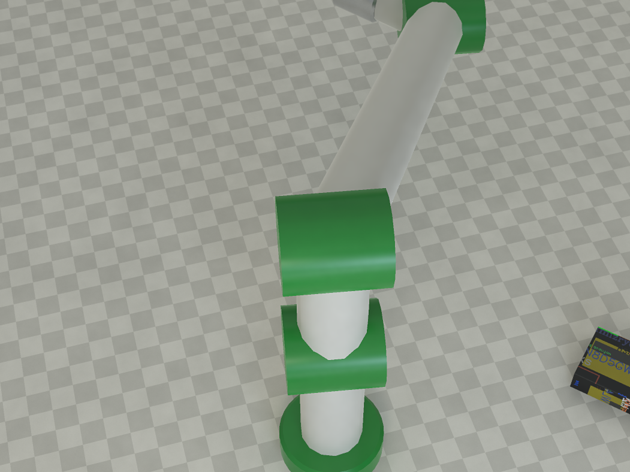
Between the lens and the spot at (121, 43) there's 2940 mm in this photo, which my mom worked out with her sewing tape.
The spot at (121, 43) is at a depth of 2940 mm.
